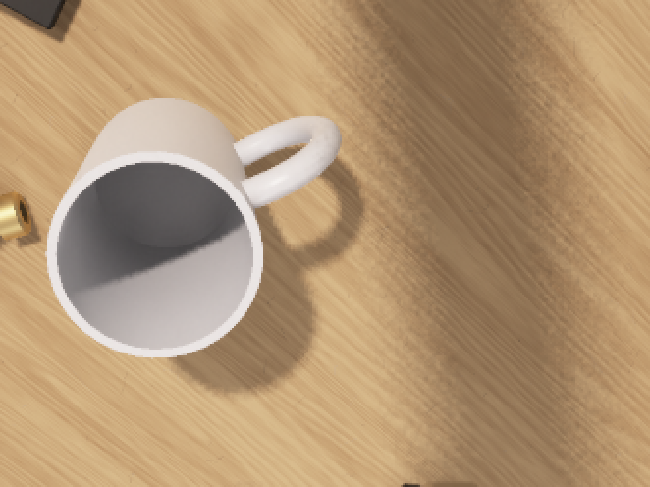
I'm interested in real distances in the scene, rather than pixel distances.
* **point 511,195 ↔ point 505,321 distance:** 0.059 m
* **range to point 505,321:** 0.412 m
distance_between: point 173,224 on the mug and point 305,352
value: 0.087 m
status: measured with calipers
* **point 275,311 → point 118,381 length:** 0.081 m
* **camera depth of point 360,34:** 0.365 m
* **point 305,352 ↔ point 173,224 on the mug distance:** 0.087 m
